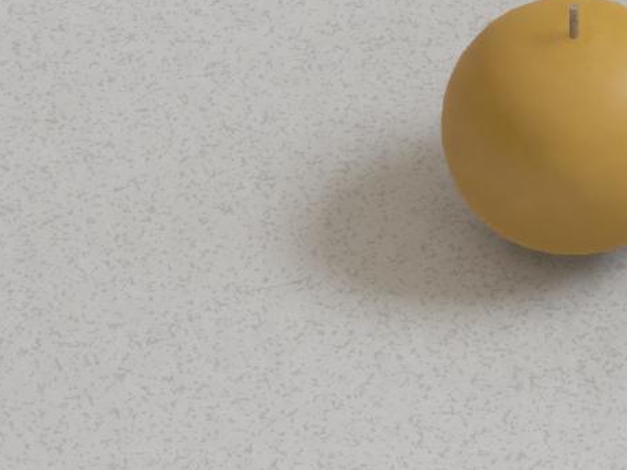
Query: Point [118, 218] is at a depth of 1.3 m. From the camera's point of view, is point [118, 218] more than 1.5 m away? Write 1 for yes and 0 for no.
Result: 0
